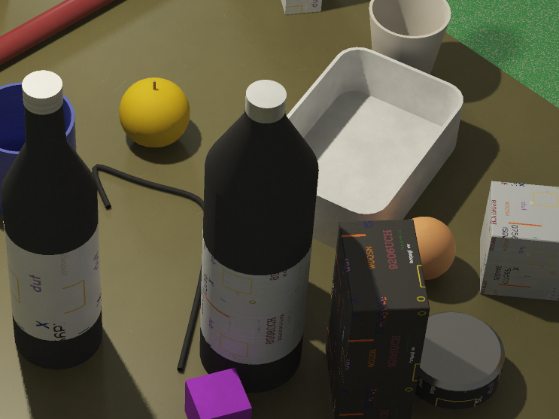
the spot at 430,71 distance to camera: 181 cm
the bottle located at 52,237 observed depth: 143 cm
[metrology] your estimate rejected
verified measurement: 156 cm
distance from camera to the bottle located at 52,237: 156 cm
